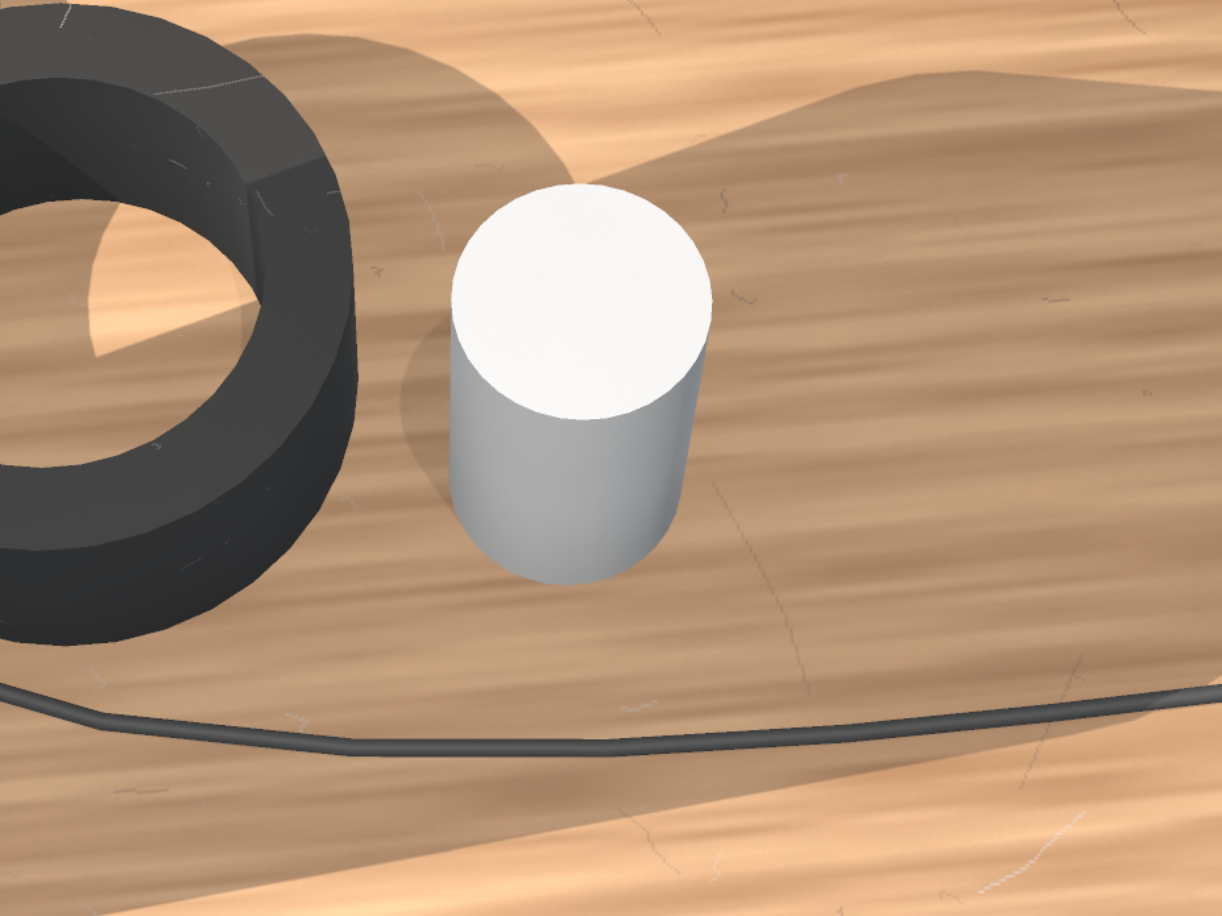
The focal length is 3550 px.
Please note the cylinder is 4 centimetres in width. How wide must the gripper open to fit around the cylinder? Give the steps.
Physical size = 4.0 cm, as given
No estimate is needed, so the answer is 4.0 cm.
